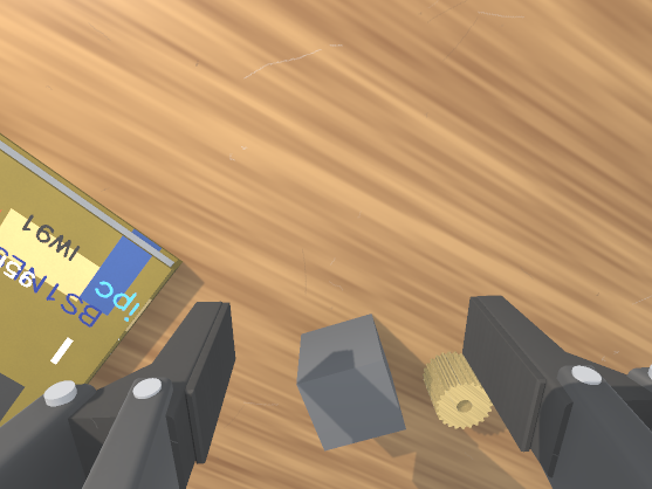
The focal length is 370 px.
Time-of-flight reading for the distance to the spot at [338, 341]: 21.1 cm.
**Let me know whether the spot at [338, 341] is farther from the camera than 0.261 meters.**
no

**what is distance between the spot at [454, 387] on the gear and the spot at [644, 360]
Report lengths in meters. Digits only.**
0.135

